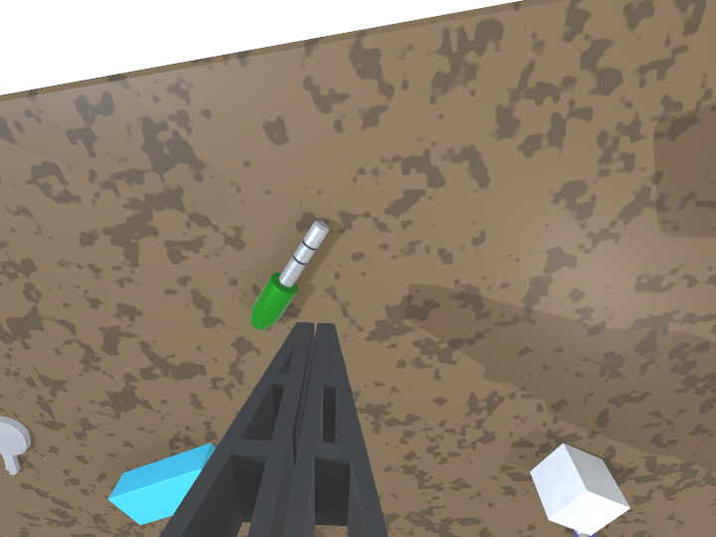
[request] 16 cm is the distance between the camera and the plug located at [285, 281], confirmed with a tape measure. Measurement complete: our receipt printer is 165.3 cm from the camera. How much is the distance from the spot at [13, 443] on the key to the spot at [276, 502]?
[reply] 23.5 cm.
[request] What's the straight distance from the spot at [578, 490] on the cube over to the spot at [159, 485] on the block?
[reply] 21.2 cm.
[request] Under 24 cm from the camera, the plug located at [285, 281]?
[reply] Yes.
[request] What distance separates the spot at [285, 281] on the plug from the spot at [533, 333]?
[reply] 11.2 cm.
